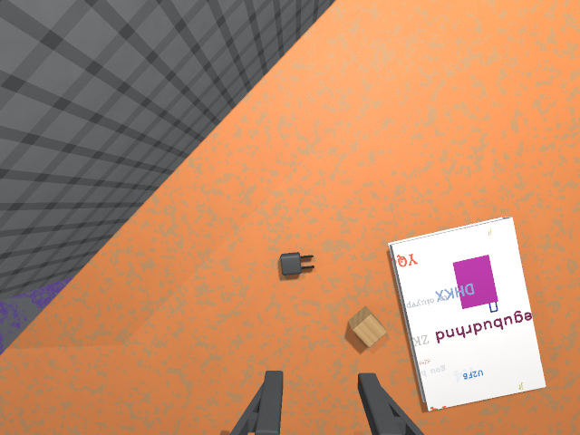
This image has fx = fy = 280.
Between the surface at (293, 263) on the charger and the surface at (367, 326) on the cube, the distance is 11 cm.
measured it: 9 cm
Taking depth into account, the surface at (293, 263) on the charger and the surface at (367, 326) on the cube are 9 cm apart.
